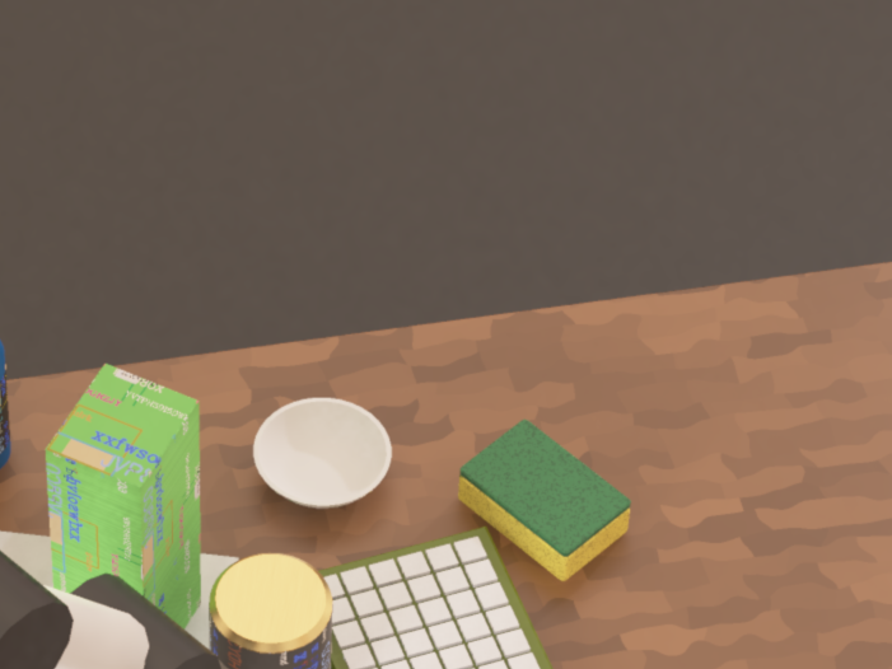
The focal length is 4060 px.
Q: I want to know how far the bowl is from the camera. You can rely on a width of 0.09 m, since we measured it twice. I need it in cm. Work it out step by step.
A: Physical span = 9.0 cm (given)
Edges: (253, 452), (390, 452)
Span in pixels = 390 - 253 = 137 px
Distance from the camera = focal length × physical span / span in pixels = 4060 × 9.0 / 137 = 266.7 cm
